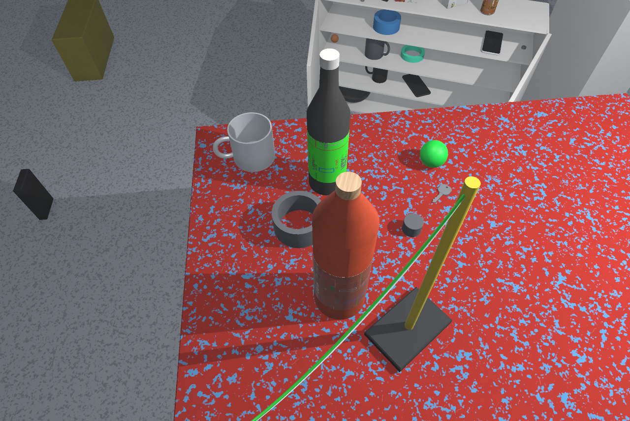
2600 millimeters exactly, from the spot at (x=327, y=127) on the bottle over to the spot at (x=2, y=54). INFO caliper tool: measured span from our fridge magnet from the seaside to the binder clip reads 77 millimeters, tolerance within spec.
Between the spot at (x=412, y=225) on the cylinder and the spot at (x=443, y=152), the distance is 164 millimeters.
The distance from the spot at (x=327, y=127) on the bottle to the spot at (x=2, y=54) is 2600 millimeters.
